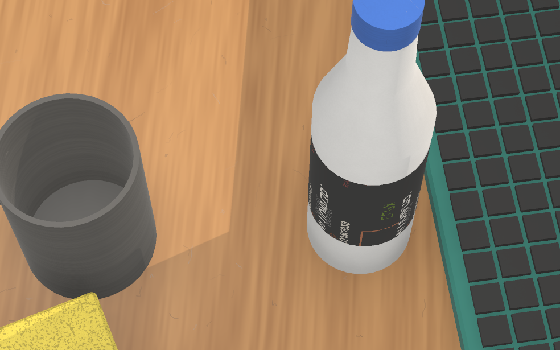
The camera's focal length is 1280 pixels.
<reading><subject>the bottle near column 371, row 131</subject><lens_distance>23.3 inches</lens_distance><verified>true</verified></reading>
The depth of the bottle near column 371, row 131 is 23.3 inches.
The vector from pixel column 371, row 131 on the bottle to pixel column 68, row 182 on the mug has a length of 9 inches.
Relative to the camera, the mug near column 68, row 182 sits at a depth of 29.4 inches.
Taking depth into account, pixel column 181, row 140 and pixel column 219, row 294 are 4 inches apart.
